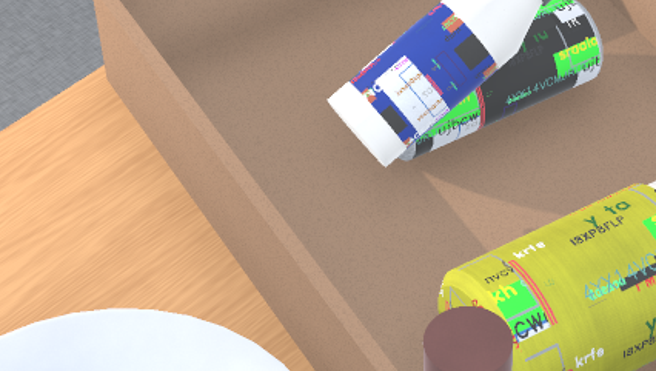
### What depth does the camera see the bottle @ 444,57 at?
41.9 inches

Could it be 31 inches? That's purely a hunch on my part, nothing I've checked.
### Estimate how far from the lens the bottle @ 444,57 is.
41.9 inches

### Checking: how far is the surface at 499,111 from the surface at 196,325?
8.6 inches

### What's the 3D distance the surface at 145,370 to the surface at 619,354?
9.6 inches

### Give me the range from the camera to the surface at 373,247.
43.6 inches

